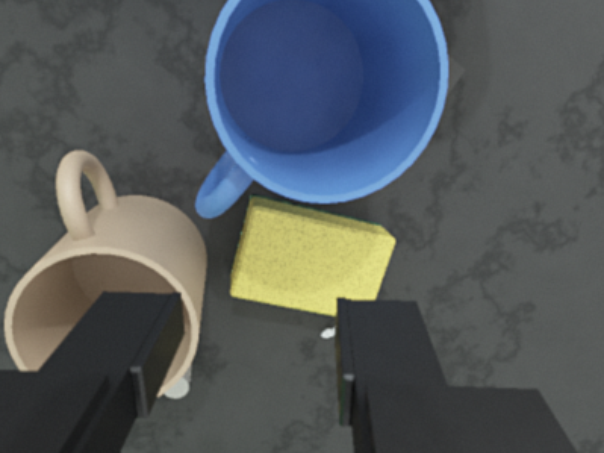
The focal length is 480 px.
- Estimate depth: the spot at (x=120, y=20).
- approx. 26.3 cm
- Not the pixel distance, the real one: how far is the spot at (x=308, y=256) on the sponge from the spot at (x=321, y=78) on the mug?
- approx. 10.7 cm
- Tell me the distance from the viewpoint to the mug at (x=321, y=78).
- approx. 28.4 cm
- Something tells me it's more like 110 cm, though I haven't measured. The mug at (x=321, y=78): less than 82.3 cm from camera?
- yes
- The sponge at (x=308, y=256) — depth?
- approx. 28.8 cm
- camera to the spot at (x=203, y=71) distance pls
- approx. 27.7 cm
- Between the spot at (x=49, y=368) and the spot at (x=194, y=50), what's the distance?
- approx. 23.7 cm
